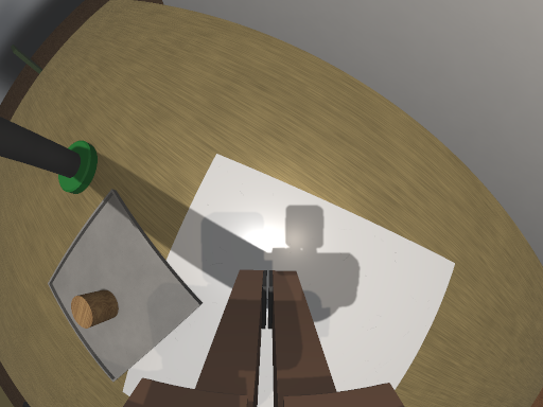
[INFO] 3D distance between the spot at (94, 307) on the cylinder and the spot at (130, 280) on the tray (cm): 6.7
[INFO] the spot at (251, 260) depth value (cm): 27.2
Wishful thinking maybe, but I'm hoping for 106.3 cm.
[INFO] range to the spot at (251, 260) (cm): 27.2
